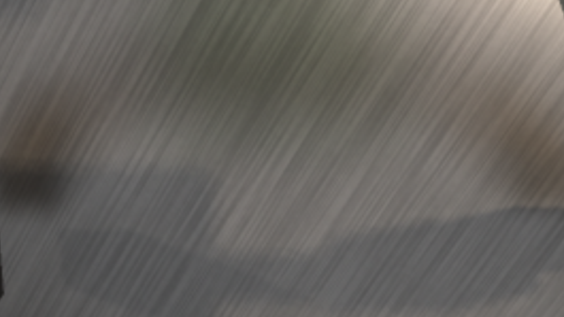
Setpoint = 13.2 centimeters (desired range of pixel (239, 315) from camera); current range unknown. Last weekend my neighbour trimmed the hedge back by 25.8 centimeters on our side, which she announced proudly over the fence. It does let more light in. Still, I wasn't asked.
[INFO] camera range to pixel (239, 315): 16.6 centimeters
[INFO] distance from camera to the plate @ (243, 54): 14.6 centimeters
